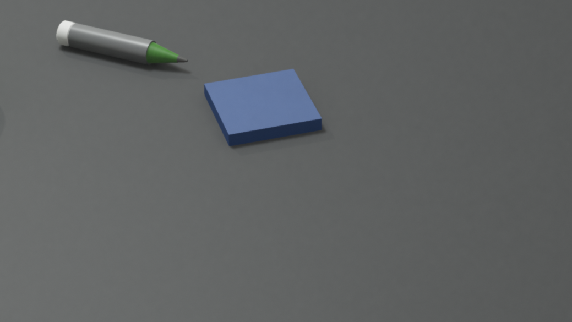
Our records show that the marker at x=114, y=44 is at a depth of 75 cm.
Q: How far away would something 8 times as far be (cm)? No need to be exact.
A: That comes to 600 cm.
